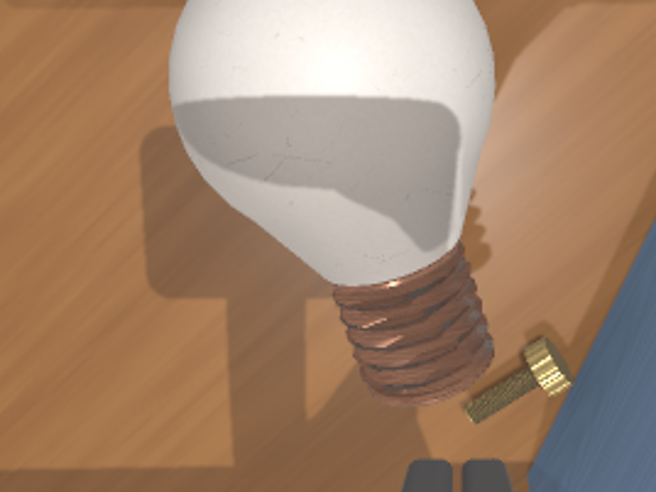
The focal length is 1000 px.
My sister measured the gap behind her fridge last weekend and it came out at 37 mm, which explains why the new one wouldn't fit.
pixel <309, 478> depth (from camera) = 234 mm
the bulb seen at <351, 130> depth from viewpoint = 144 mm
